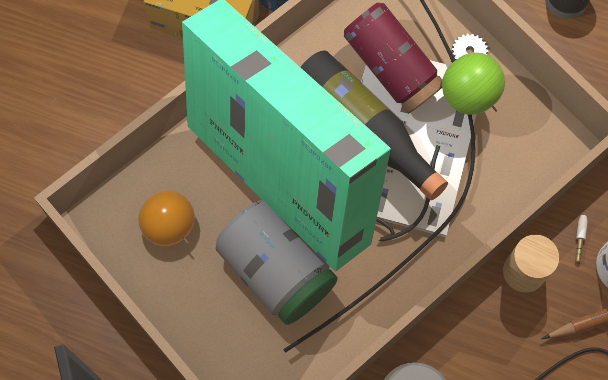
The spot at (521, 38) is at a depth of 139.1 centimeters.
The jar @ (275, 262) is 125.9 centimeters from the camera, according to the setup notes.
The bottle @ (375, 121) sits 133 centimeters from the camera.
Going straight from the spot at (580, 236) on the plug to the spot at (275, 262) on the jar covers 38.6 centimeters.
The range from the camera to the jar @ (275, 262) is 125.9 centimeters.
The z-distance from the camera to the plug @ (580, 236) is 135.5 centimeters.
